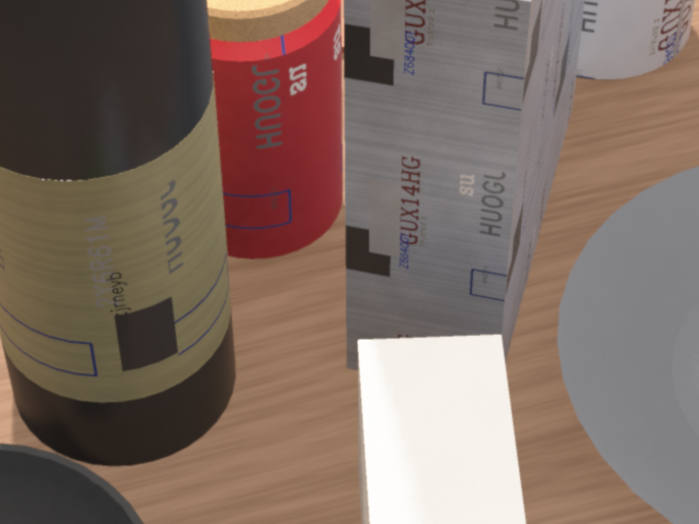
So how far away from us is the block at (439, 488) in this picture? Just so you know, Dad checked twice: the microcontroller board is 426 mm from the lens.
618 mm
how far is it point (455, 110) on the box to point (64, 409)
186 mm
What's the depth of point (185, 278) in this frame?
657 mm
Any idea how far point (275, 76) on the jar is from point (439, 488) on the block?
177 mm
